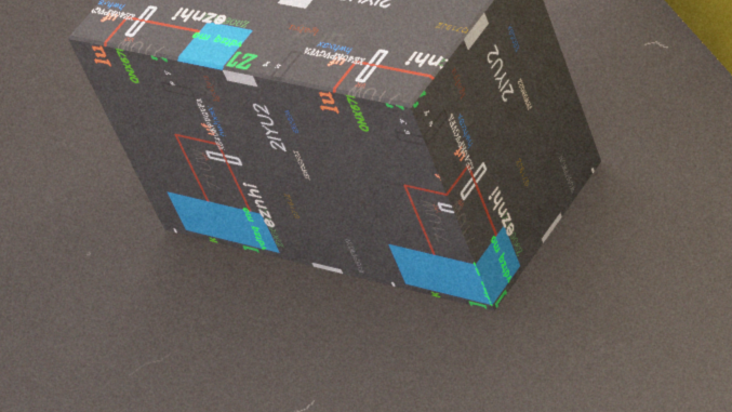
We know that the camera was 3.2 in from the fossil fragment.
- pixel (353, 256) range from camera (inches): 33
